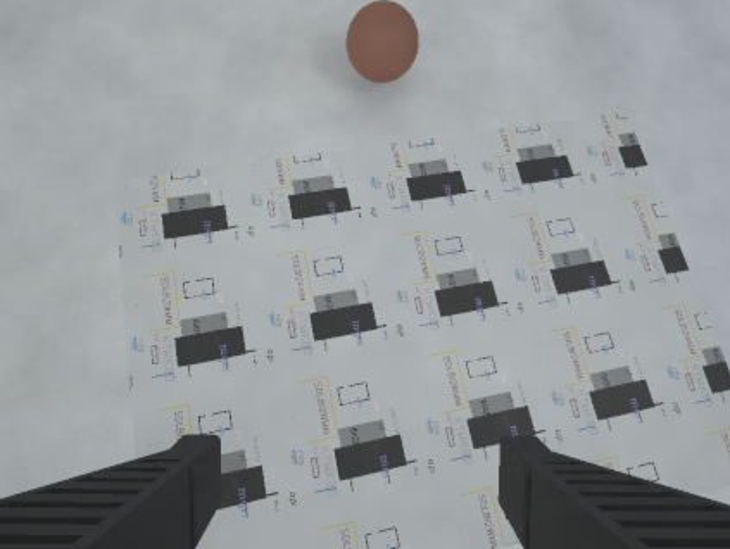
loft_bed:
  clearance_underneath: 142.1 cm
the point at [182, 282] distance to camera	22.3 cm
